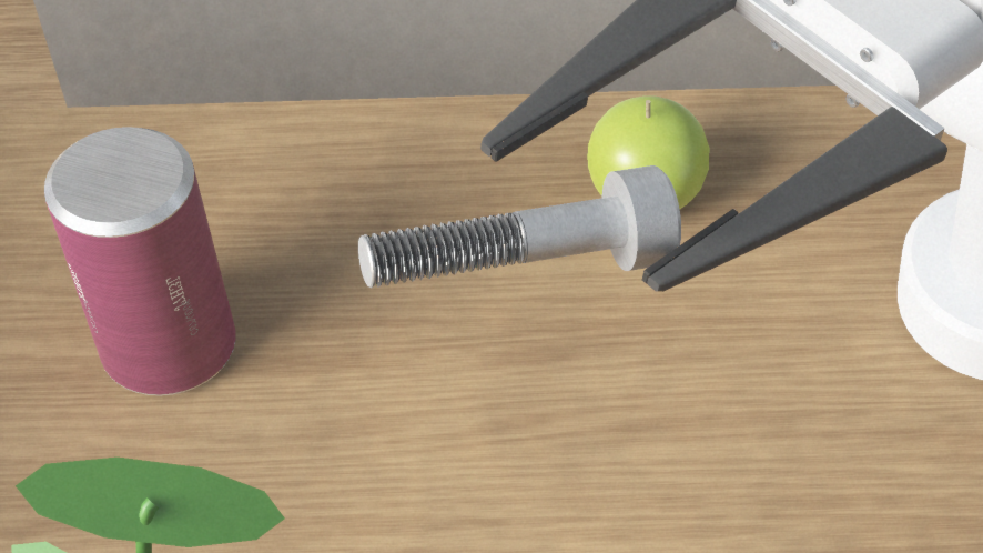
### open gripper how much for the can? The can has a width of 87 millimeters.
The physical width of the can comes out to 87 millimeters.

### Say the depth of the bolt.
Relative to the camera, the bolt sits at a depth of 847 millimeters.

